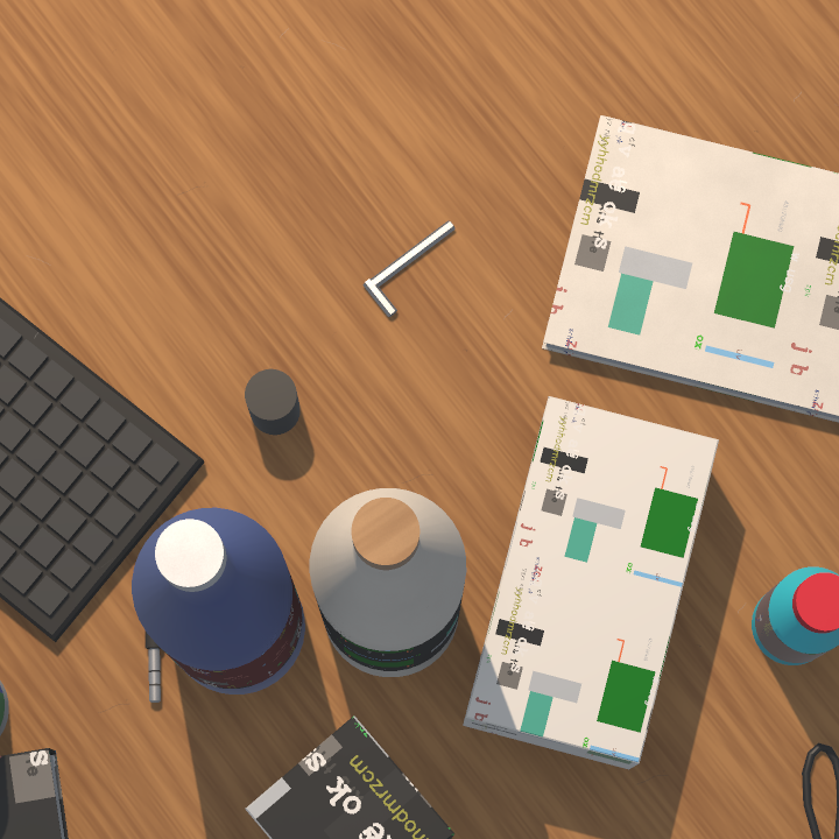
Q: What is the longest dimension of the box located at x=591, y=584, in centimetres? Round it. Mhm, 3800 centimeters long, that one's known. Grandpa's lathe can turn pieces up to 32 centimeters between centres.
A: That 3800 centimeters doesn't fit this picture. I'd estimate 18 centimeters.
